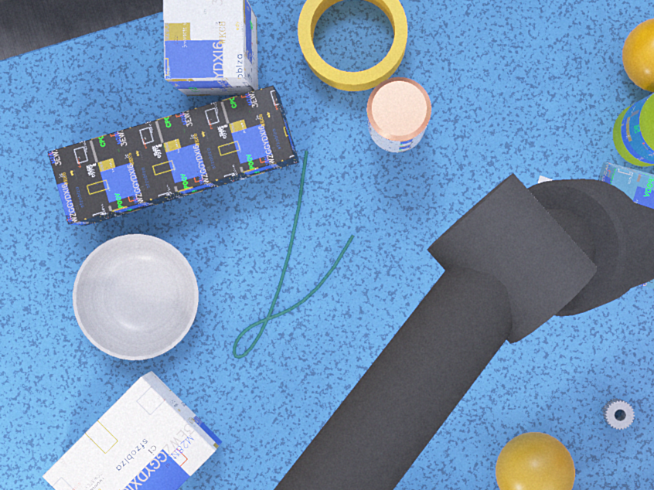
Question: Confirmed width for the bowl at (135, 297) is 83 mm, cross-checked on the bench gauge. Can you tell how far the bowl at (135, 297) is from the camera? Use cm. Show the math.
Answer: Physical size = 8.3 cm (from the question)
Edges: (91, 341), (179, 253)
Size in the image = √((179 - 91)² + (341 - 253)²) = 124 px
Focal length ≈ 1200 px
Distance from the camera = focal length × physical size / size in the image = 1200 × 8.3 / 124 = 80.3 cm
